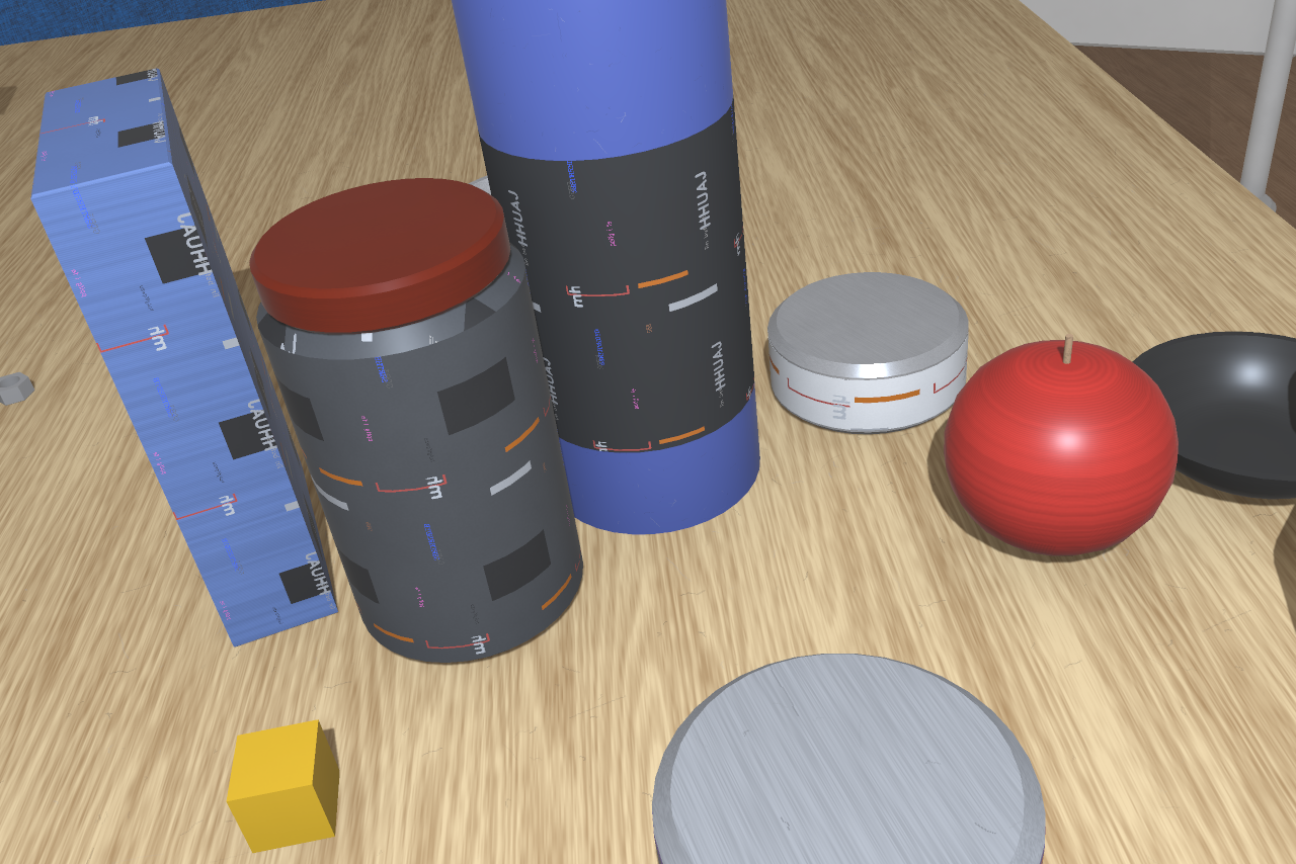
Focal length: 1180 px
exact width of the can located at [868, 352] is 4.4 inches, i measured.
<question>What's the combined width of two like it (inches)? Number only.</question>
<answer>8.8</answer>
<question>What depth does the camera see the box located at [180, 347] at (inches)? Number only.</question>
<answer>19.9</answer>
